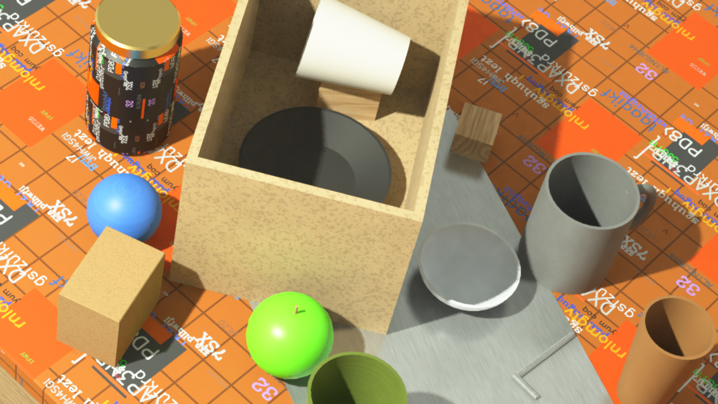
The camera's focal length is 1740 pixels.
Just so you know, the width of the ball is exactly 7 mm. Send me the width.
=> Roughly 7 cm. The 7 mm figure must have the wrong number or unit.
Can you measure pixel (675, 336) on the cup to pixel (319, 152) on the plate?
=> 38 cm
